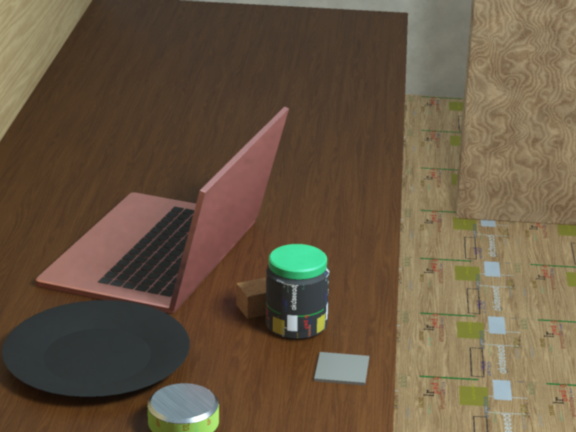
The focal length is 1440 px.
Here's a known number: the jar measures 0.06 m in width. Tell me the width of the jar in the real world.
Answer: 0.06 m
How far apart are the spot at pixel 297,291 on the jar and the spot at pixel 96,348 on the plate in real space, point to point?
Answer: approx. 0.2 m
